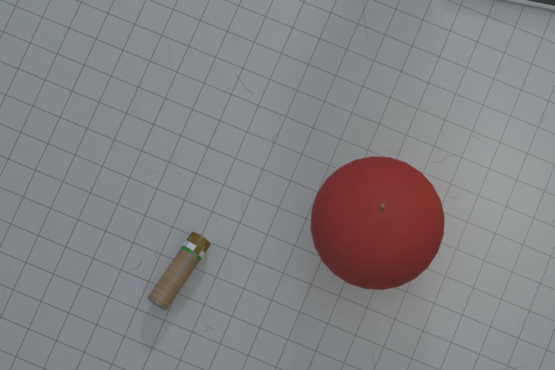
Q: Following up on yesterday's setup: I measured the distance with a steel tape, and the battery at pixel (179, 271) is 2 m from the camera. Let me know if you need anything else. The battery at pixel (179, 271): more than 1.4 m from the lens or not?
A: yes
